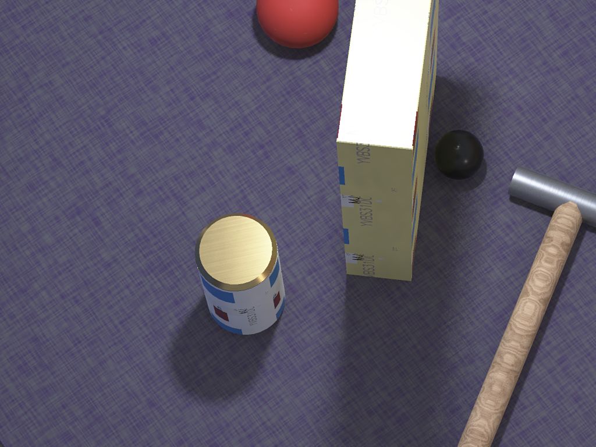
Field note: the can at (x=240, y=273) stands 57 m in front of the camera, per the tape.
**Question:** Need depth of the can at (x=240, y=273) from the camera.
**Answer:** It looks closer to 1.61 m, so I'd double-check that 57 m.

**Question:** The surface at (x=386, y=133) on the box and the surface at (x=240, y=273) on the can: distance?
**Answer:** I get 0.21 m.

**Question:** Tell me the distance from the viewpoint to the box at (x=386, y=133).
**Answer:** The depth is 1.47 m.

